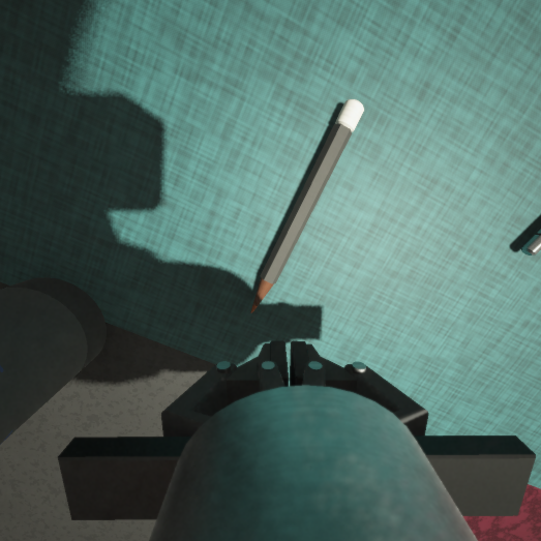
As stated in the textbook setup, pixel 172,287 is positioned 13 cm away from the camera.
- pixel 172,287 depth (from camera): 13 cm
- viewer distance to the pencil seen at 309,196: 11 cm
